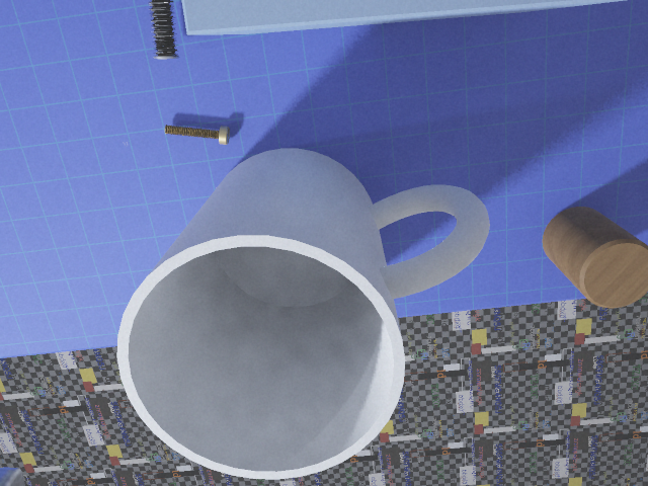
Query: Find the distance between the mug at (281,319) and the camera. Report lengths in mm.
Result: 239 mm
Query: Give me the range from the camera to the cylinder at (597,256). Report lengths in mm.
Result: 197 mm
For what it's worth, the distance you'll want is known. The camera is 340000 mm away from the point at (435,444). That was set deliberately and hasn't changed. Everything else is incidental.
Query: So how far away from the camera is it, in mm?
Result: 340000 mm can't be right. It looks like about 1381 mm.
